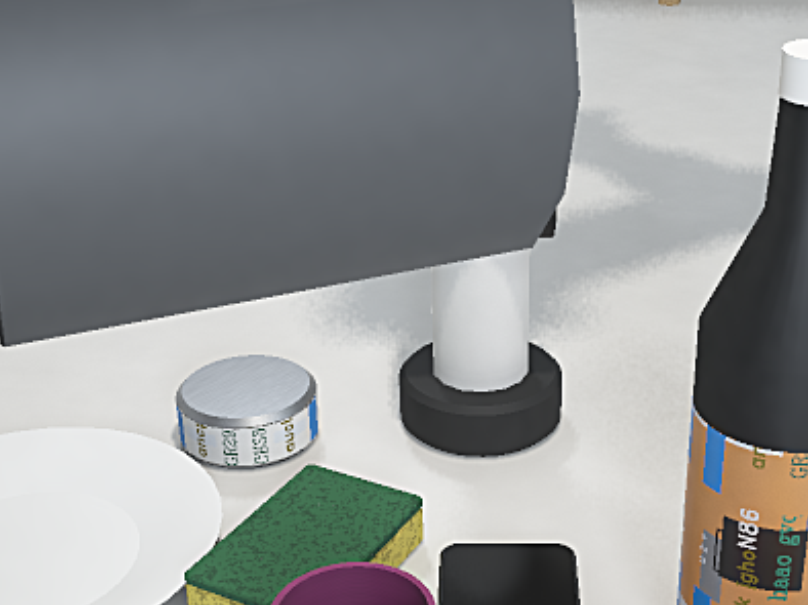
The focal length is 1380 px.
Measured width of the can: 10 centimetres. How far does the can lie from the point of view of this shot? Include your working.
Real size ≈ 10.0 cm, as given
Edge pixels: (179, 416), (316, 407)
Apparent size = √((316 − 179)² + (416 − 407)²) = 137 px
Depth = focal length × real size ÷ apparent size = 1380 × 10.0 ÷ 137 = 100.7 cm
